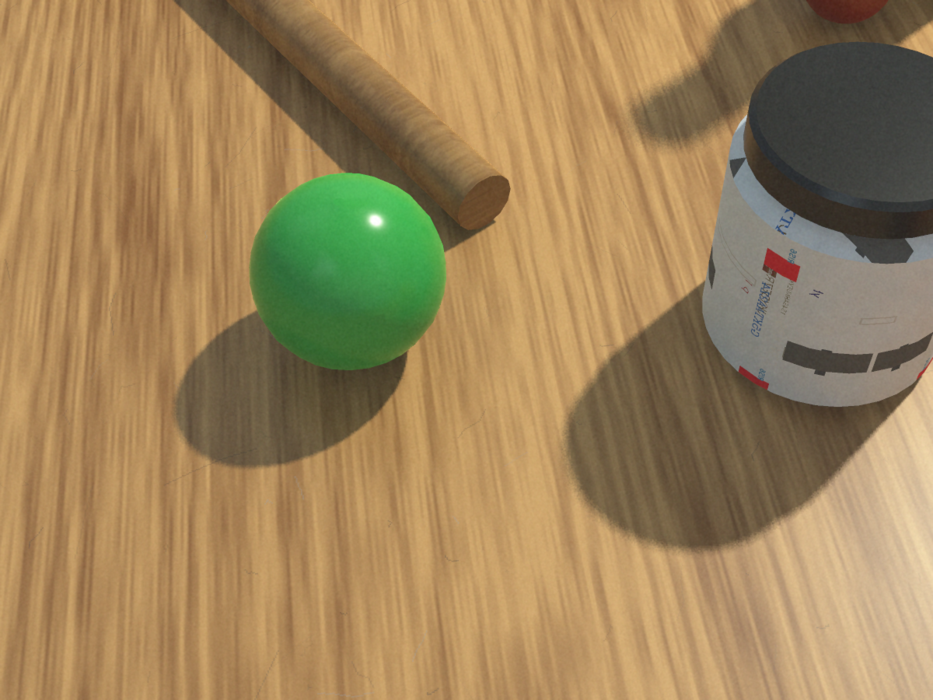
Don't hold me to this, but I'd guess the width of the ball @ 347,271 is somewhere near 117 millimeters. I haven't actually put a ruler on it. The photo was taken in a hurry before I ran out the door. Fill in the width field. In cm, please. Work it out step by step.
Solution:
Distance from the camera ≈ 42.8 cm
Edge pixels: (270, 330), (425, 213)
Apparent size = √((425 - 270)² + (330 - 213)²) = 194 px
Focal length ≈ 1300 px
Physical size = distance from the camera × apparent size / focal length = 42.8 × 194 / 1300 = 6.4 cm
